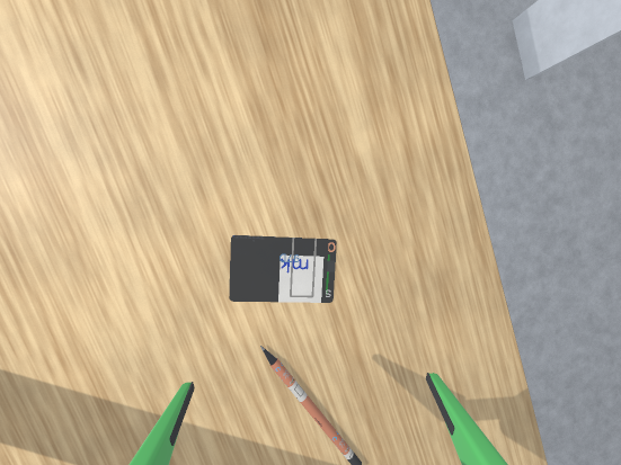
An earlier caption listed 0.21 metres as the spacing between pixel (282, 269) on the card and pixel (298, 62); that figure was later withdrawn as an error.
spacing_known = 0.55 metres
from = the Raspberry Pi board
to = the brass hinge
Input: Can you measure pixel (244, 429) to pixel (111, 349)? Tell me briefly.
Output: Around 0.127 metres, point to point.
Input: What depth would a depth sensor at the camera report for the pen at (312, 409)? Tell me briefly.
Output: Somewhere near 0.244 metres.
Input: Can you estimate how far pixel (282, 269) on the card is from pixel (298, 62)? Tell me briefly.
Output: About 0.163 metres, straight-line.
